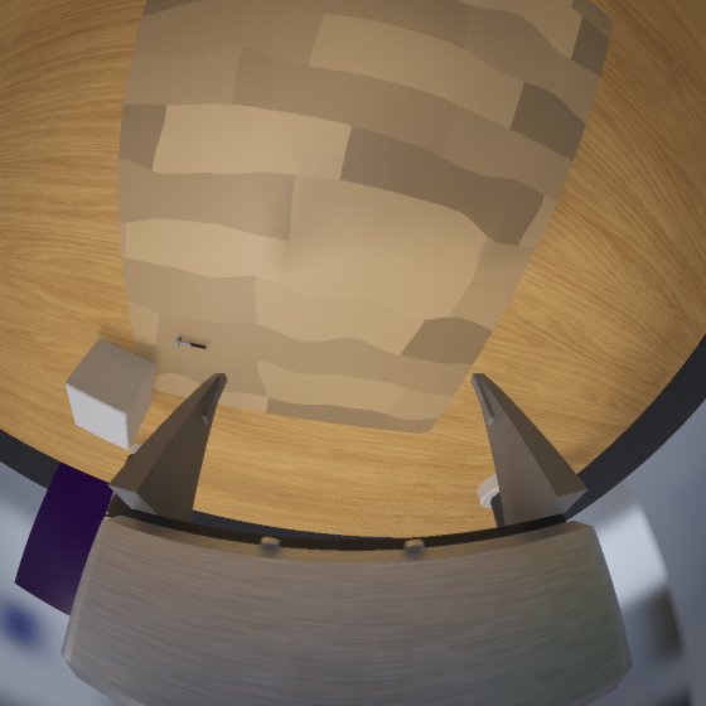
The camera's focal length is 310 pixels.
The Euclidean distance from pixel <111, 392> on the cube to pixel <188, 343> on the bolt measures 7 cm.
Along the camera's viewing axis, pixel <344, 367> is 22.4 cm out.
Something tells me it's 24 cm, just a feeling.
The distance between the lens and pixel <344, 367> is 22.4 cm.
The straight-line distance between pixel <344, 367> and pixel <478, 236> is 12.6 cm.
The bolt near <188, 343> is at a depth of 20 cm.
